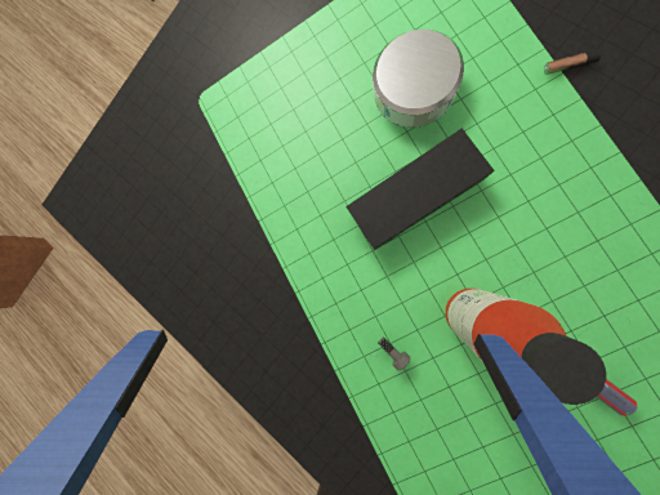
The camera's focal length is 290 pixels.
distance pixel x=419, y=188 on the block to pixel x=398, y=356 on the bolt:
164 mm
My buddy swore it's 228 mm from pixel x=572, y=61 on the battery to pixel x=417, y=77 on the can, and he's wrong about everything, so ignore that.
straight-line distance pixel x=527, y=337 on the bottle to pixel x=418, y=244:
156 mm
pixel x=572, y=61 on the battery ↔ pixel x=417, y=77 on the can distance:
147 mm
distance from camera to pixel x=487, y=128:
296 mm
